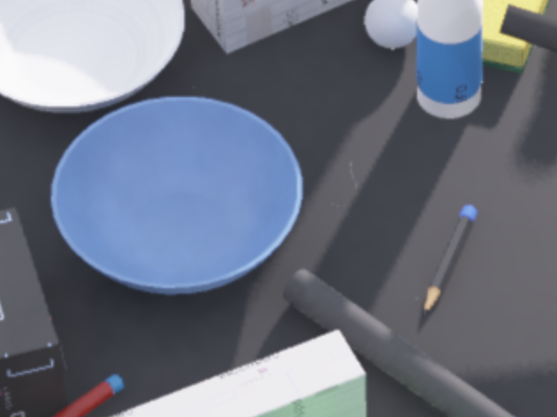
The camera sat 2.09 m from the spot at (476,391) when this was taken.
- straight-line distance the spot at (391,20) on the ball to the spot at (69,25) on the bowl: 0.22 m
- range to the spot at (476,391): 2.09 m
